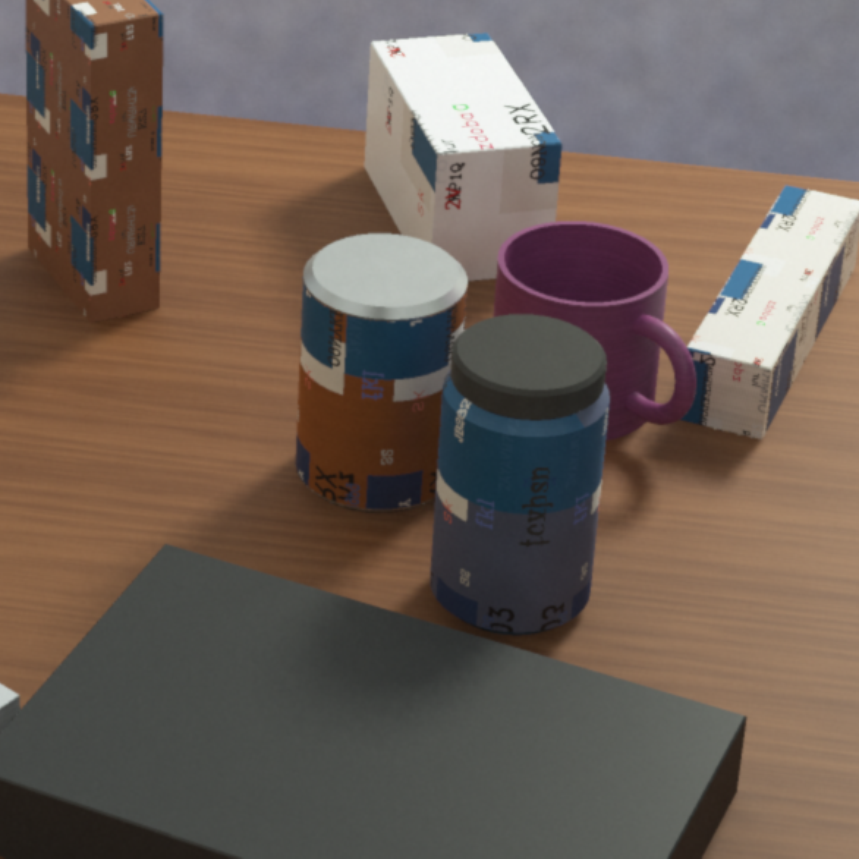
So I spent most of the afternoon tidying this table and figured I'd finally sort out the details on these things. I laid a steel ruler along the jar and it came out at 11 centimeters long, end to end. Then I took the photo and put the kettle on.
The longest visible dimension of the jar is 11 centimeters.
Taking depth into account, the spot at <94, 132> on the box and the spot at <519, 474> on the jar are 26 centimeters apart.
